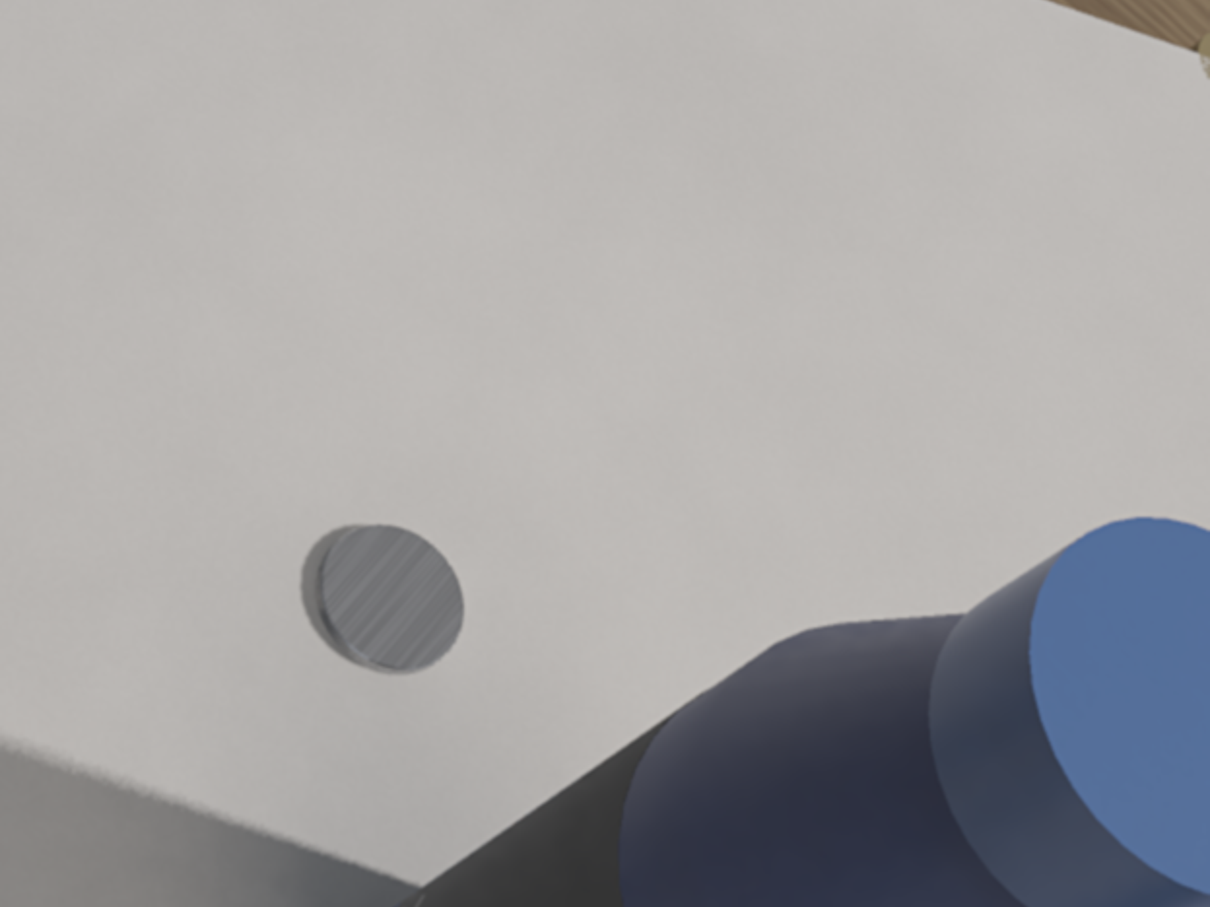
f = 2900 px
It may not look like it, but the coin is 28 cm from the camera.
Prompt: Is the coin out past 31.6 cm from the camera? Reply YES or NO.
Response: NO

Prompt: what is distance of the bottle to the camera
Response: 19 cm

